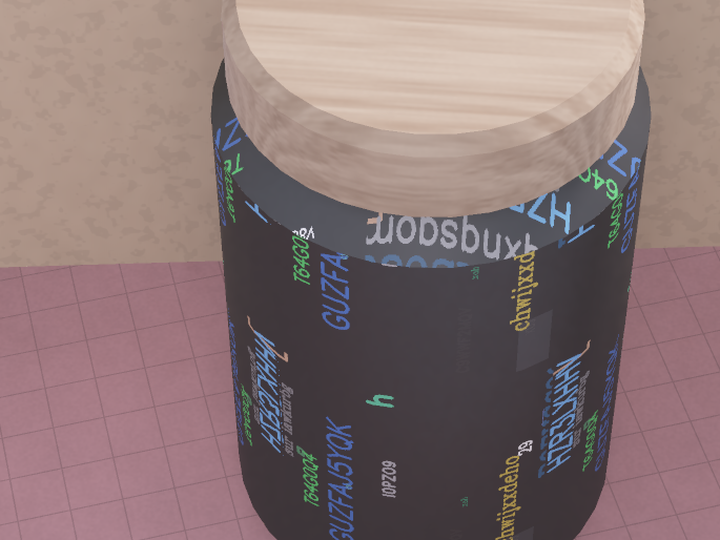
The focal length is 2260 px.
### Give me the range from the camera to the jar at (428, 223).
0.289 meters.

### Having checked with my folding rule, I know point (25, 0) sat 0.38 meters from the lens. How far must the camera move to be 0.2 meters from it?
0.18 meters.

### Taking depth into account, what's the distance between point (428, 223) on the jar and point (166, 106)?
0.102 meters.

